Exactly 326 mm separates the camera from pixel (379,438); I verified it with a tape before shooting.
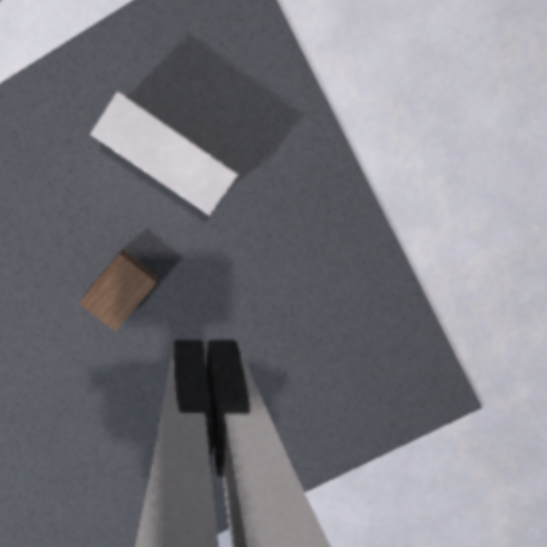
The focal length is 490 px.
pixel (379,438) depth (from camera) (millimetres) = 326
